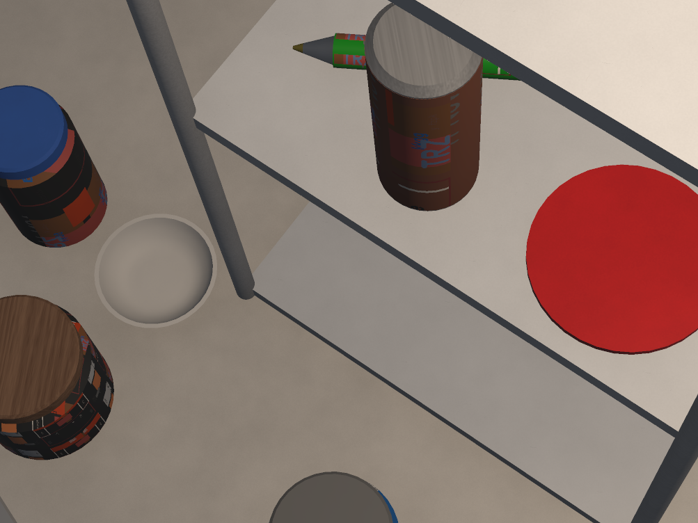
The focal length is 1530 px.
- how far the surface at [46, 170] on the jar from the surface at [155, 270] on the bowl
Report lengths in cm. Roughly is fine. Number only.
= 12
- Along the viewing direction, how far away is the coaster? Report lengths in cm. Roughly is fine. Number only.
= 78
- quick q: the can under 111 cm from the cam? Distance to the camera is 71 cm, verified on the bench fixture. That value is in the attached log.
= yes
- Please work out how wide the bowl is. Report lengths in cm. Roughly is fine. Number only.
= 9
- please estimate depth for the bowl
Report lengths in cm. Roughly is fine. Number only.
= 111
